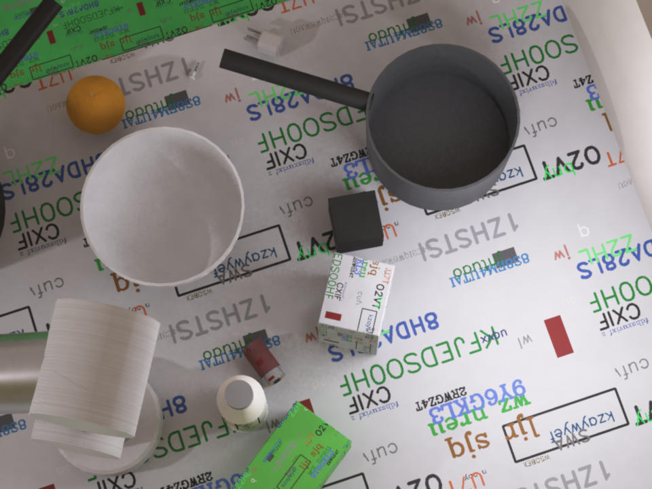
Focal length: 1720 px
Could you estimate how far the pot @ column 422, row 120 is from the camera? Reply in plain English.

I'd estimate 1.99 meters.

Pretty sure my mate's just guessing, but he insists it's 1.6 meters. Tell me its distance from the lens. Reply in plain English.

1.99 meters from the camera.

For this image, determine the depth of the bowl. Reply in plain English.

The depth is 1.97 meters.

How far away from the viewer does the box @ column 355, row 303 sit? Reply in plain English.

About 1.82 meters from the camera.

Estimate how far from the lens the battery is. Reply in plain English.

Approximately 1.9 meters.

